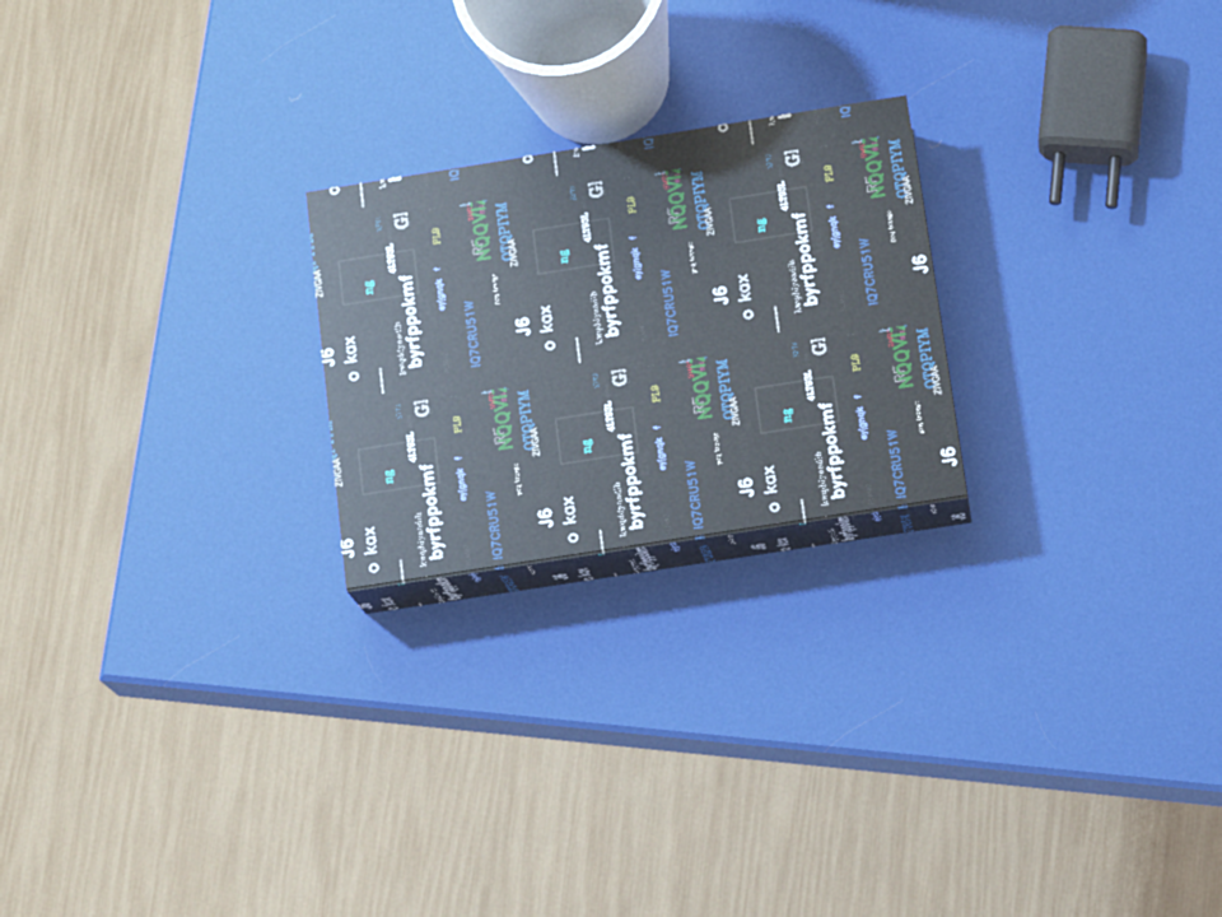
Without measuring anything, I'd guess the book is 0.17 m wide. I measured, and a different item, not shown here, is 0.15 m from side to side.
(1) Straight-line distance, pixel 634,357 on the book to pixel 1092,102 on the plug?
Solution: 0.18 m
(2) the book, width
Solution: 0.15 m
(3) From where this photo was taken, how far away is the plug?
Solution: 1.32 m
